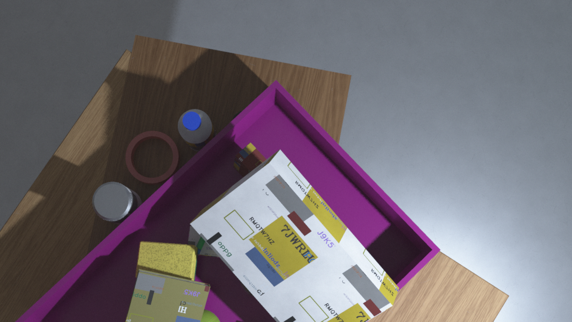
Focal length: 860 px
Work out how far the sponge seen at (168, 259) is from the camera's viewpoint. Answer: 1.48 meters.
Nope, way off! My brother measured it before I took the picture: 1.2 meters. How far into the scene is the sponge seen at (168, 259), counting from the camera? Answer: 1.2 meters.
